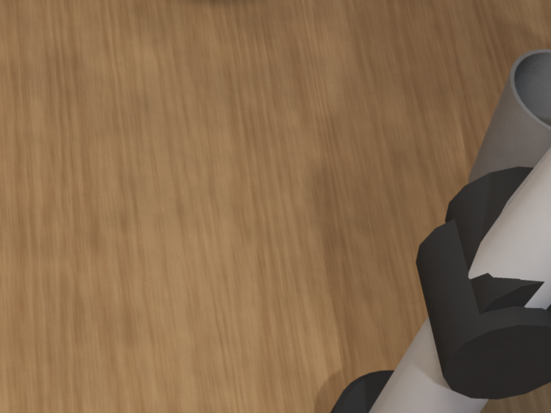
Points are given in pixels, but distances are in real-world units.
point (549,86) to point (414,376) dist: 0.3 m
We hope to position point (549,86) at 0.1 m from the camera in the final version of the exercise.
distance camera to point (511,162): 1.5 m
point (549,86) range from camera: 1.5 m
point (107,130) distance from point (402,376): 0.3 m
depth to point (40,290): 1.3 m
